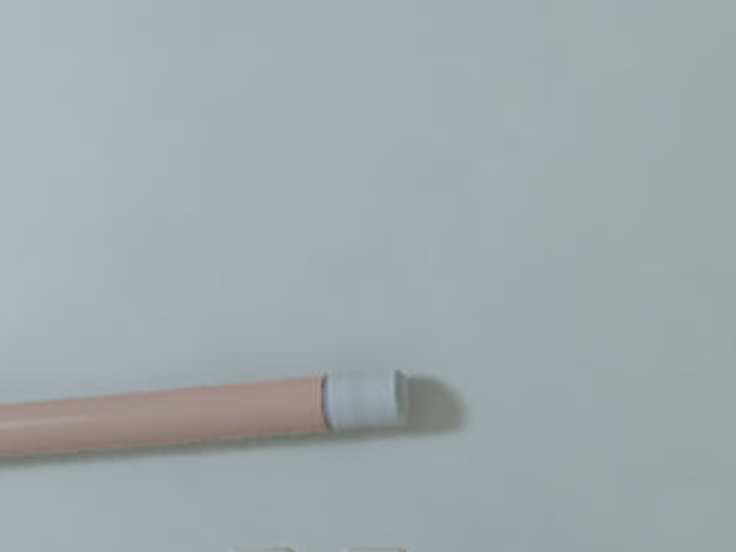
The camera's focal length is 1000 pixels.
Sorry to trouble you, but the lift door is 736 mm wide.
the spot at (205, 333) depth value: 155 mm
